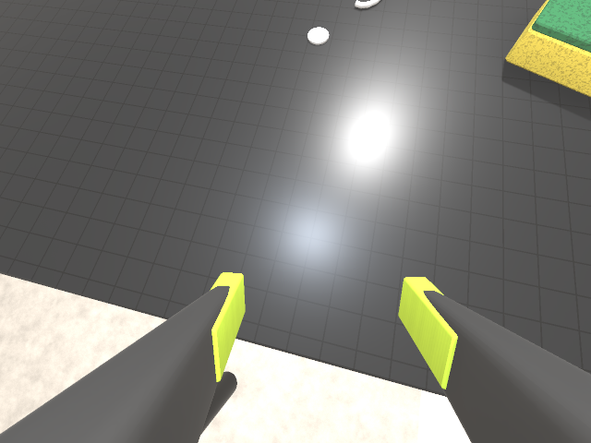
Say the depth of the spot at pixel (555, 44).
197 millimeters
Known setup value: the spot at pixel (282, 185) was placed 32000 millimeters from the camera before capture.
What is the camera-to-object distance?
About 203 millimeters, going by the photo. Is 32000 millimeters a typo?
